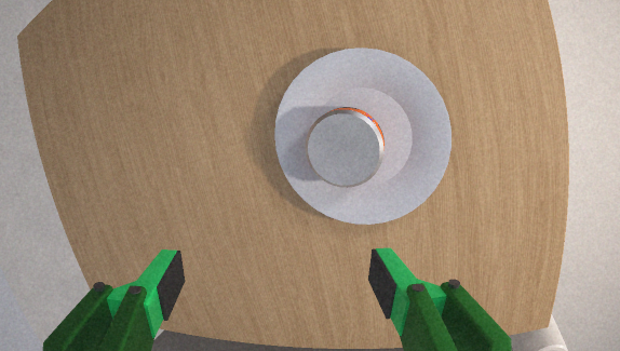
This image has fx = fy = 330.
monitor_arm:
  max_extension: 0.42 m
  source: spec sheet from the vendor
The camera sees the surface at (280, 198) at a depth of 0.421 m.
